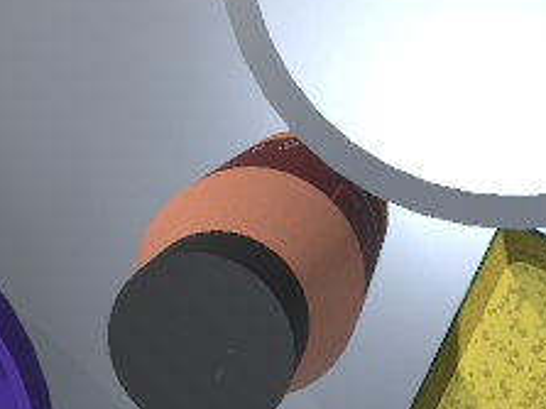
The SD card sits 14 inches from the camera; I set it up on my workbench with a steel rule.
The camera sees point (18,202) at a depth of 9.2 inches.
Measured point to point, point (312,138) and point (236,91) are 5.4 inches apart.
